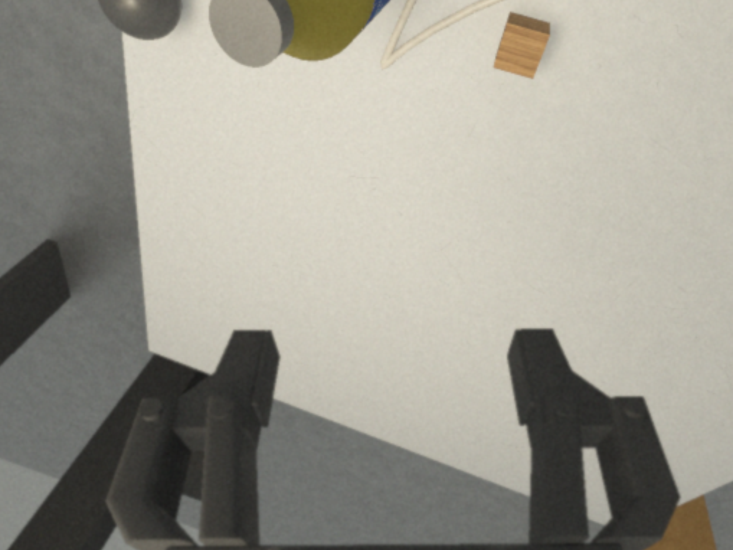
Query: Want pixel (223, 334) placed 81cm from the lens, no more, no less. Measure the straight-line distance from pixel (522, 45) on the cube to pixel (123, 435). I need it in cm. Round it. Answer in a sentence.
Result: The segment joining pixel (522, 45) on the cube and pixel (123, 435) has a length of 195cm.
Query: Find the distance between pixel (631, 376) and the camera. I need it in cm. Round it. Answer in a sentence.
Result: Pixel (631, 376) is at a depth of 54cm.
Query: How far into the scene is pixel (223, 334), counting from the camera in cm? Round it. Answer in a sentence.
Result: The depth of pixel (223, 334) is 69cm.
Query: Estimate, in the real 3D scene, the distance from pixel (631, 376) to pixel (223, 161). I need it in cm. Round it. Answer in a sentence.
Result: A straight line from pixel (631, 376) to pixel (223, 161) would be 50cm long.
